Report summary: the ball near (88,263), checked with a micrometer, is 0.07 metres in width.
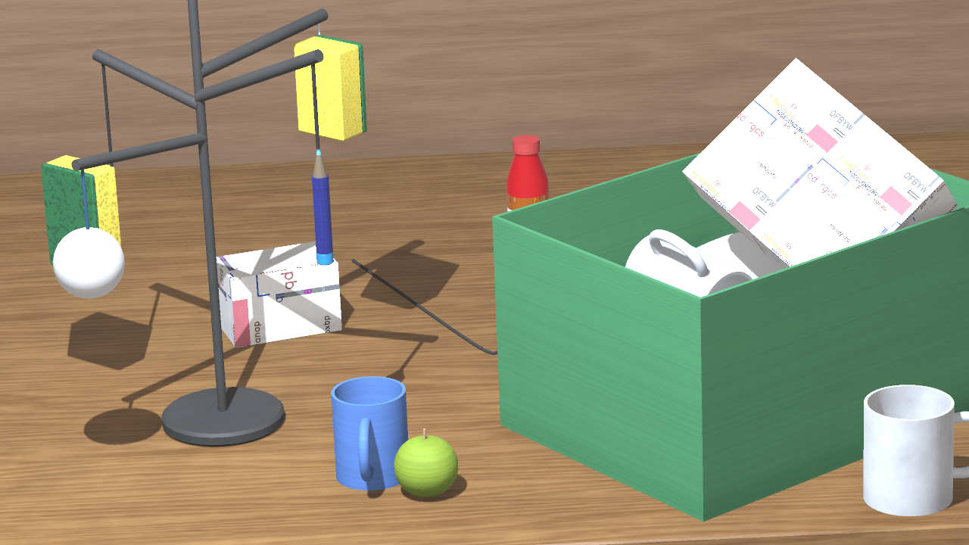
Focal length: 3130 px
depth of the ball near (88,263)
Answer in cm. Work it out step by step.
True span ~ 7.0 cm (given)
Edge pixels: (63, 287), (113, 238)
Span in the image = sqrt((113 - 63)**2 + (287 - 238)**2) = 70 px
Depth = focal length * true span / span in the image = 3130 * 7.0 / 70 = 313.0 cm
